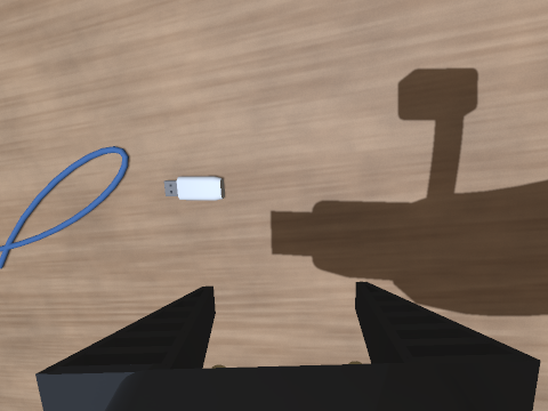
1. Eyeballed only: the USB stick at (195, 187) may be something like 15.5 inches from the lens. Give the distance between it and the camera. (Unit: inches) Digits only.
11.5
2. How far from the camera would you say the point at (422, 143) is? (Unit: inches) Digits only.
9.8
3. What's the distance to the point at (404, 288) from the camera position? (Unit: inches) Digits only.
10.8
